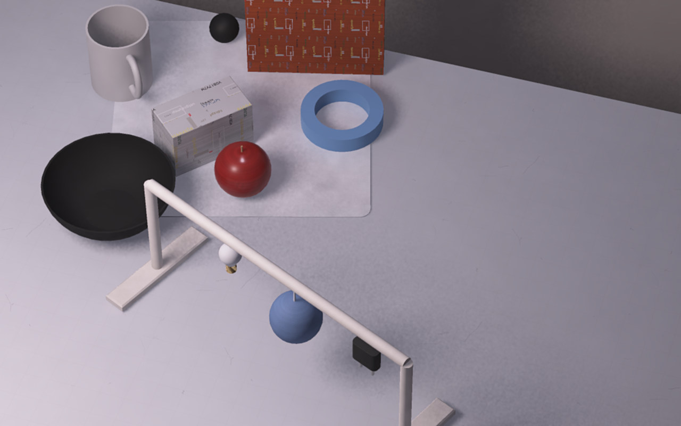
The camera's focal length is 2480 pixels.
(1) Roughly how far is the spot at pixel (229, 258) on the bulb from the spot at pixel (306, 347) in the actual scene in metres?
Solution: Around 0.18 metres.
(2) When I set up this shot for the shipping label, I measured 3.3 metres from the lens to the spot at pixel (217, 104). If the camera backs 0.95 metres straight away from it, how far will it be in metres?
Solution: 4.25 metres.
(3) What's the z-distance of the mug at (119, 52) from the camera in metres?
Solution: Around 3.34 metres.
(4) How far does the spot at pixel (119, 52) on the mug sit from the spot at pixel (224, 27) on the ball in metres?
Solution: Around 0.18 metres.
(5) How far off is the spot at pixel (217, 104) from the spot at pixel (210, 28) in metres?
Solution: Around 0.2 metres.
